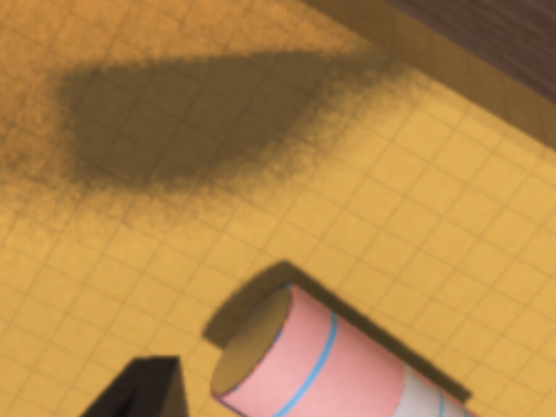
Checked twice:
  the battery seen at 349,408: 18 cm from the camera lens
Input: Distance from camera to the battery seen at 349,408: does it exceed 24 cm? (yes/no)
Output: No.
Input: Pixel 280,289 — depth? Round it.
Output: ~19 cm.
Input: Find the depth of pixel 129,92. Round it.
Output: ~18 cm.
